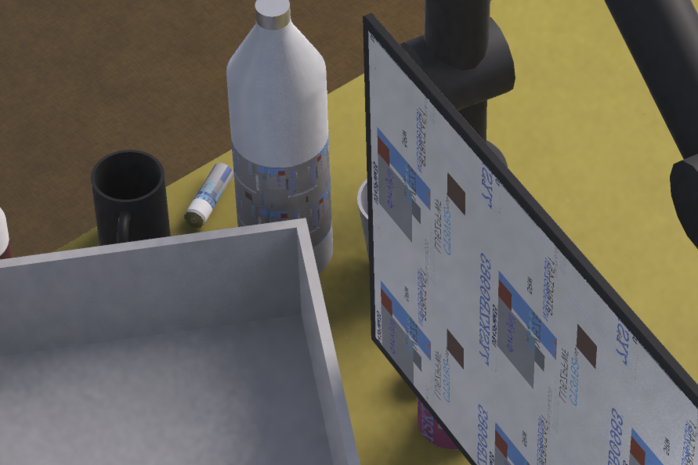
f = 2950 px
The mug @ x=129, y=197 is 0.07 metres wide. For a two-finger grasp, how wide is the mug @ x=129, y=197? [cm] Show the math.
Actual span ≈ 7.0 cm, as given
So the width is 7.0 cm.
